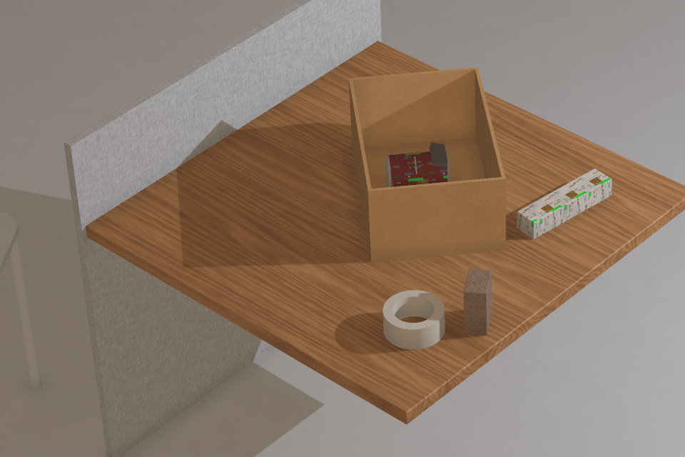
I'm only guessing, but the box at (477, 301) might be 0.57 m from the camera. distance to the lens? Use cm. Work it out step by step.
Actual span ≈ 5.0 cm
Edges: (464, 302), (491, 302)
Span in pixels = 491 - 464 = 27 px
Focal length ≈ 2420 px
Distance from the camera = focal length · actual span / span in pixels = 2420 · 5.0 / 27 = 448.1 cm
